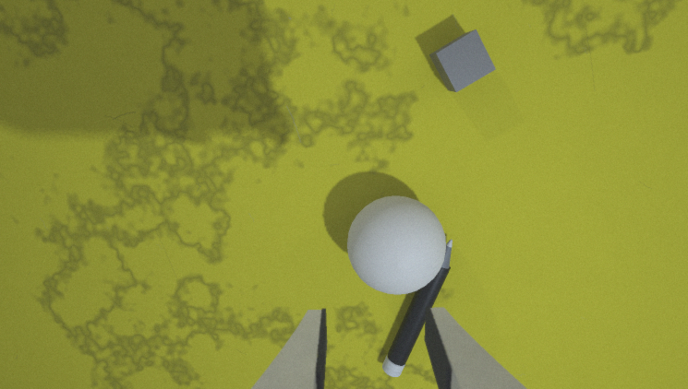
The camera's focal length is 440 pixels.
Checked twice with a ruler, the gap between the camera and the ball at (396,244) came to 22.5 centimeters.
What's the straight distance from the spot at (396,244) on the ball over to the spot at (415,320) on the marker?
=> 8.2 centimeters
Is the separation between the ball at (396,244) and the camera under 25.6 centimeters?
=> yes
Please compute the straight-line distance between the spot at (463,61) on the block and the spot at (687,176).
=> It comes to 16.2 centimeters.
